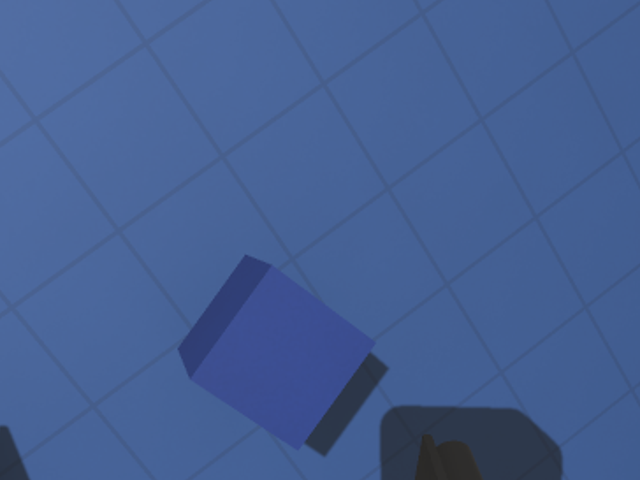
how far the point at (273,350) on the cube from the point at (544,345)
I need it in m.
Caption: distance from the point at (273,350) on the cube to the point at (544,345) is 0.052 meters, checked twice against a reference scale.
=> From what you told me, 0.052 meters.
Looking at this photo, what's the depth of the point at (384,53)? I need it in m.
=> That's 0.097 meters.
